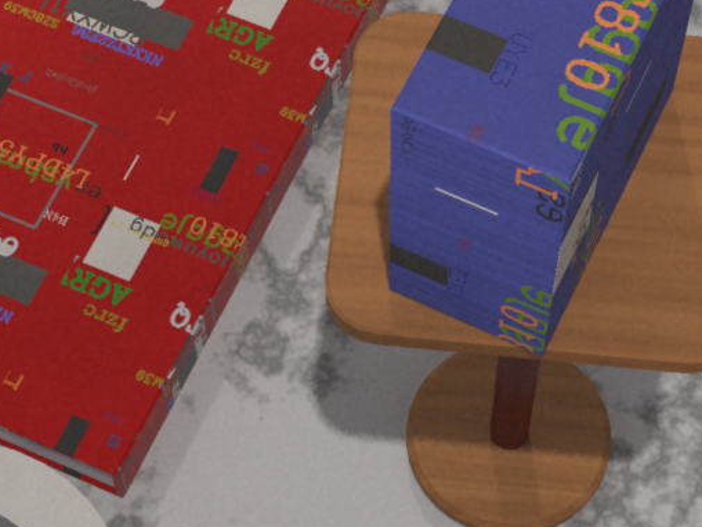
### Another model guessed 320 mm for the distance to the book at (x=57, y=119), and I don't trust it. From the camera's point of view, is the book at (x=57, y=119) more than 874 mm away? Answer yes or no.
No

